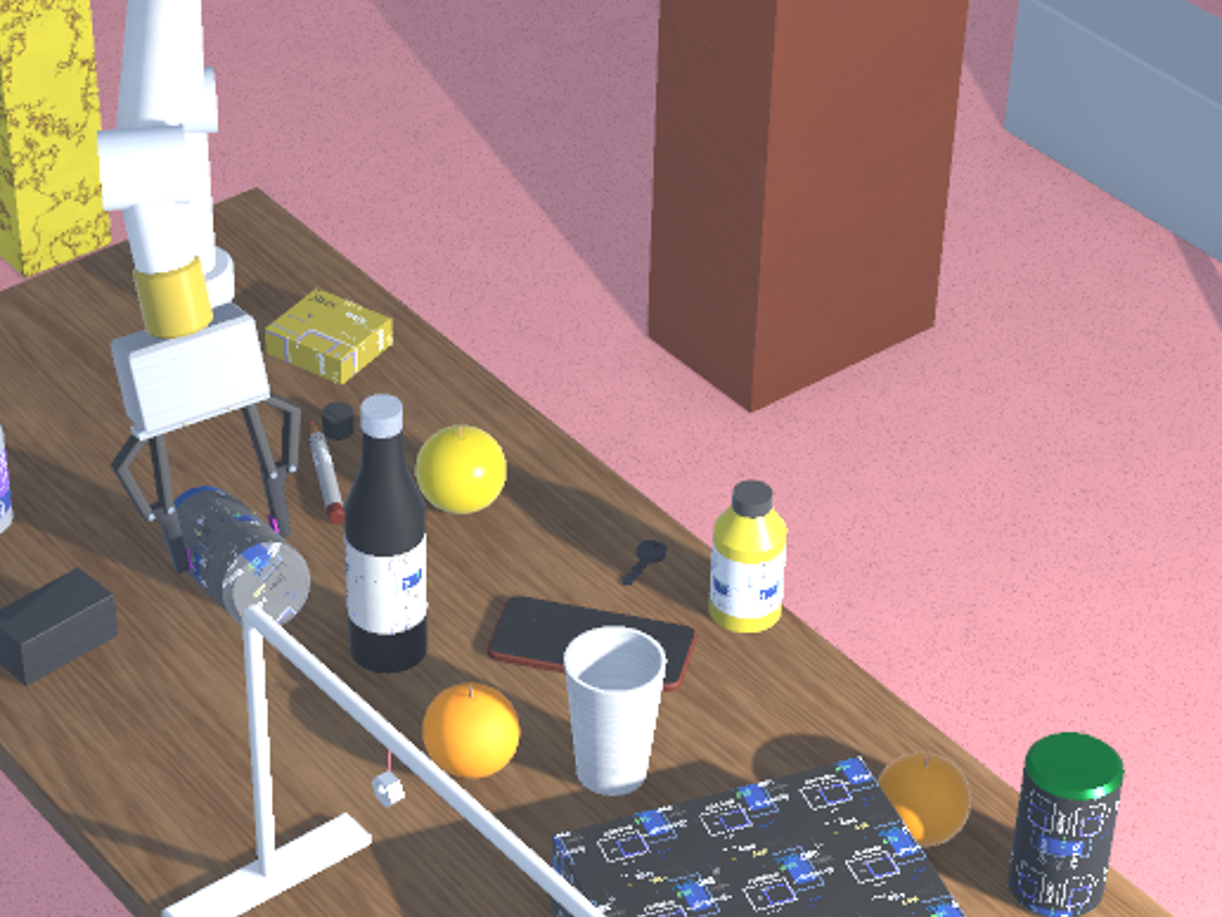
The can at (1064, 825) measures 6 centimetres across.
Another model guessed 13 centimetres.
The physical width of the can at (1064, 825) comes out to 6 centimetres.
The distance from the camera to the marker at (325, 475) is 266 centimetres.
